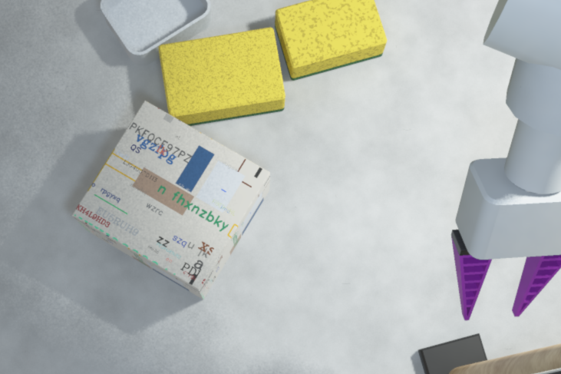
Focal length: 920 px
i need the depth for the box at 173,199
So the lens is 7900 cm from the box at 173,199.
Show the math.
7900 cm can't be right, so I'll go by the picture.
Real size: about 14.0 cm
Opposite edges: (107, 159), (239, 237)
Apparent size = sqrt((239 - 107)^2 + (237 - 159)^2) = 153 px
Distance = focal length * real size / apparent size = 920 * 14.0 / 153 = 84.2 cm
